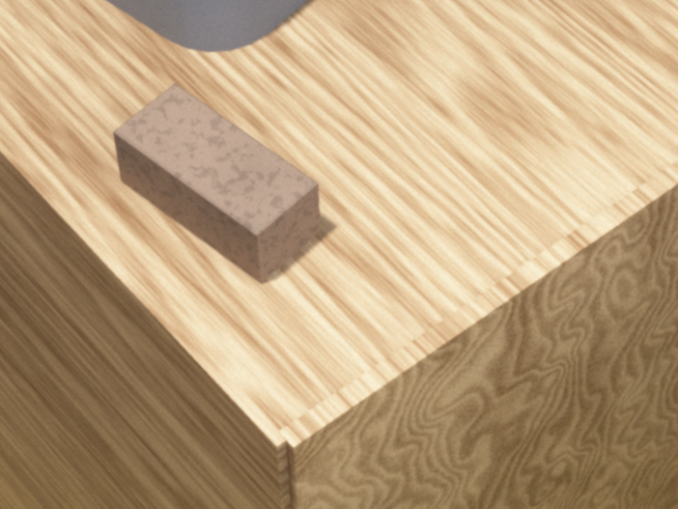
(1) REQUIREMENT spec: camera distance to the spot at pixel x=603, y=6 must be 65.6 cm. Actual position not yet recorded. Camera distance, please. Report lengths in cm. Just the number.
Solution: 73.3
